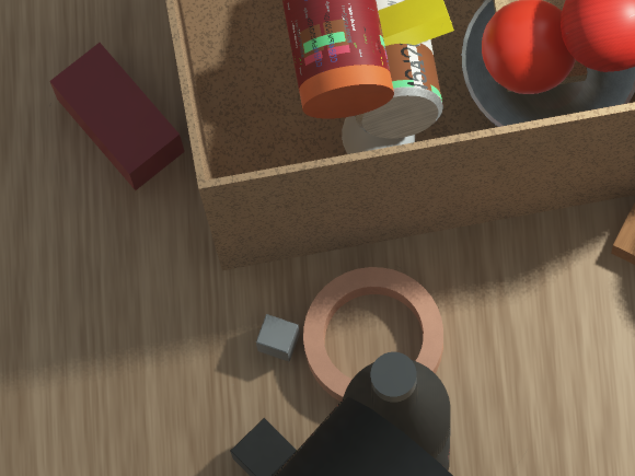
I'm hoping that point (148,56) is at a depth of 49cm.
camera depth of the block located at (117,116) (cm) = 210
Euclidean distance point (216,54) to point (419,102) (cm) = 21
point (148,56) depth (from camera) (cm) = 216
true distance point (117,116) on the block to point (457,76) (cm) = 27
